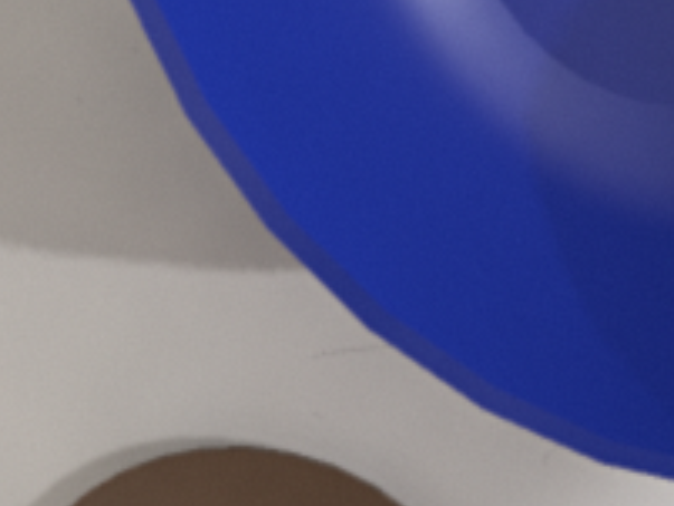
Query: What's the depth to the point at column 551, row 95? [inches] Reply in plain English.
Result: 6.7 in from the camera.
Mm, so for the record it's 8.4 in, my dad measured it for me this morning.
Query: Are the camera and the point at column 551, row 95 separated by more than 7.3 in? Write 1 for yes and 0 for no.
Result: 1
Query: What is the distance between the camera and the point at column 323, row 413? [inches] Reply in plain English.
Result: 8.8 in from the camera.
